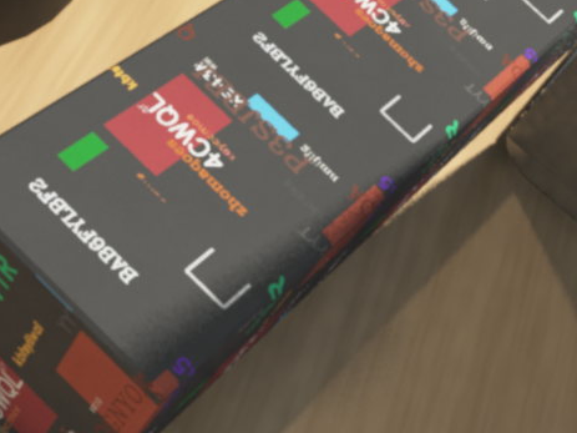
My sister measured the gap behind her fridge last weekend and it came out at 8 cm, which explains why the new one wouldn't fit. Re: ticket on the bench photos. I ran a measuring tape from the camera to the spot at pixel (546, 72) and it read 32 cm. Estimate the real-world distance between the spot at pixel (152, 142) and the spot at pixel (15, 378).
About 4 cm.

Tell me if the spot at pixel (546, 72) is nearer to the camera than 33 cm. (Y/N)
Y.

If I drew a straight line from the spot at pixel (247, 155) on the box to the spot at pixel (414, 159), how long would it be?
About 3 cm.

